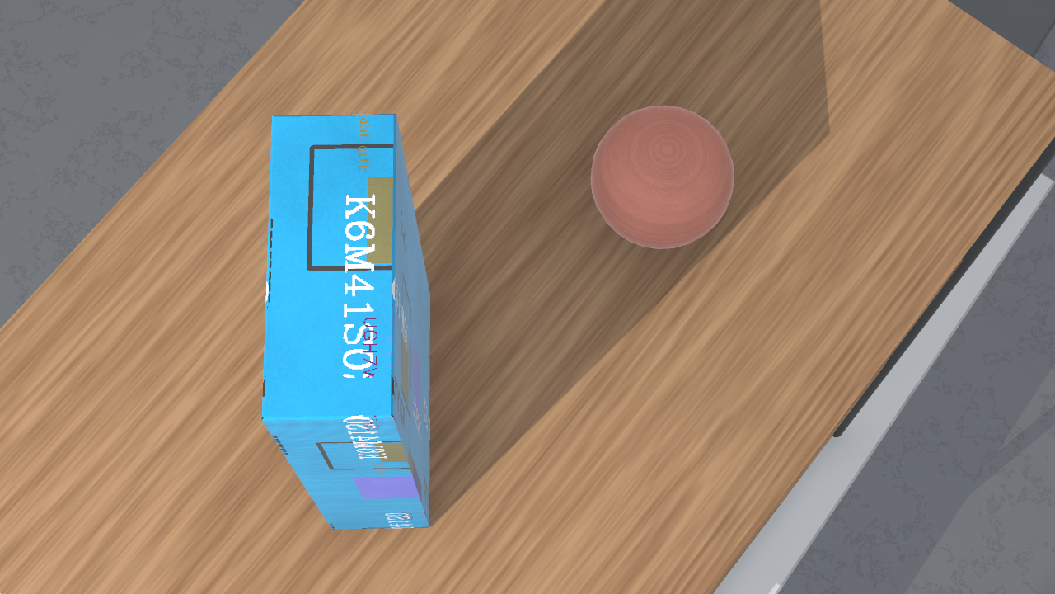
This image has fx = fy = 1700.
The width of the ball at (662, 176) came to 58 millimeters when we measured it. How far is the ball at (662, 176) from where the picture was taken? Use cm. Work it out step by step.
True span = 5.8 cm, as given
Edge pixels: (591, 177), (733, 177)
Span in the image = 733 - 591 = 142 px
Distance = focal length * true span / span in the image = 1700 * 5.8 / 142 = 69.4 cm
